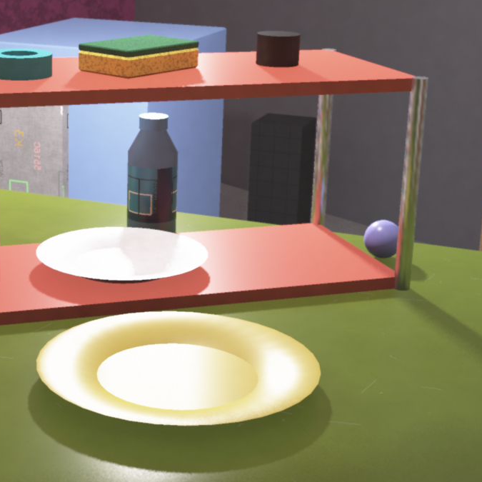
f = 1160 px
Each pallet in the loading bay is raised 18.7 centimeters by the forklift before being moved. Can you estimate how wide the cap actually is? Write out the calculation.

Depth ≈ 106.3 cm
Edge pixels: (256, 48), (299, 50)
Span in the image = sqrt((299 - 256)^2 + (50 - 48)^2) = 43 px
Actual span = depth * span in the image / focal length = 106.3 * 43 / 1160 = 3.9 cm
